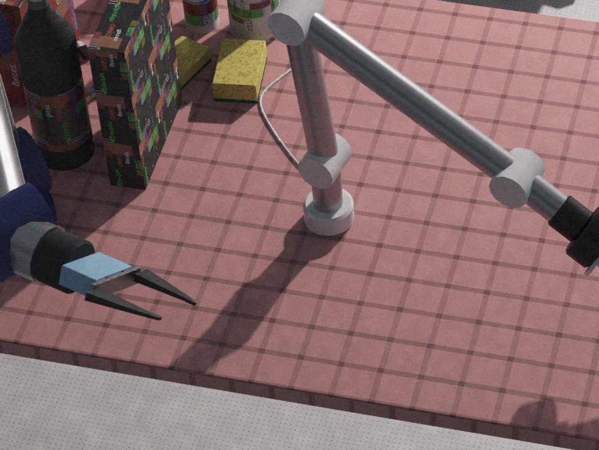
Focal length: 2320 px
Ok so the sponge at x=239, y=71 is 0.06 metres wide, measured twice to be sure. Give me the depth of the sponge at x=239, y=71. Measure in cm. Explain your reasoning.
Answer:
Actual size = 6.0 cm (your figure)
Opposite edges: (216, 65), (263, 76)
Apparent size = sqrt((263 - 216)^2 + (76 - 65)^2) = 48 px
Distance = focal length * actual size / apparent size = 2320 * 6.0 / 48 = 290.0 cm
